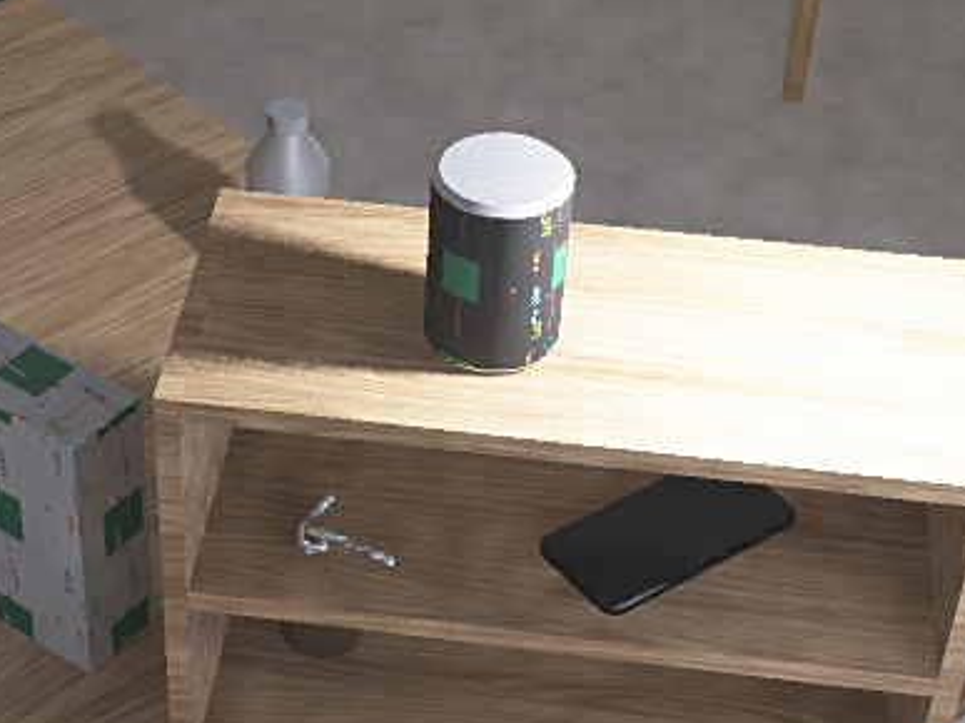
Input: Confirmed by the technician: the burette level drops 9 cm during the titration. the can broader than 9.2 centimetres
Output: No.
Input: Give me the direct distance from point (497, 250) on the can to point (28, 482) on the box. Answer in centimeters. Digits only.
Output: 36.8
